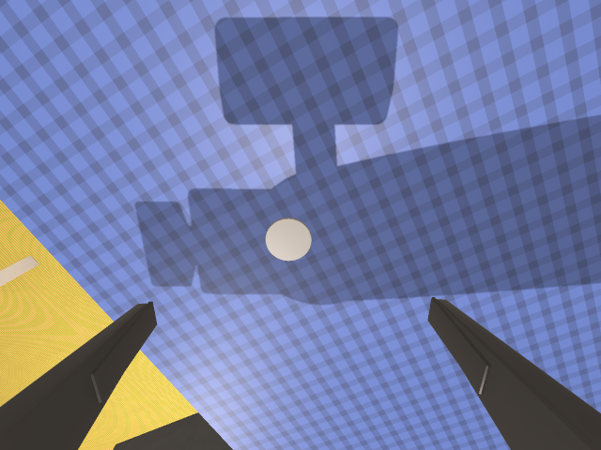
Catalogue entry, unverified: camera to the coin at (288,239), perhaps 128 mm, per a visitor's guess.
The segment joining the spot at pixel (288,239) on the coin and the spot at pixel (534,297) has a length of 141 mm.
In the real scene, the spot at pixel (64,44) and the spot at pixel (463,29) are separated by 162 mm, point to point.
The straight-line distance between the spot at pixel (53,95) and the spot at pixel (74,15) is 34 mm.
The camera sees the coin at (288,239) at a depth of 145 mm.
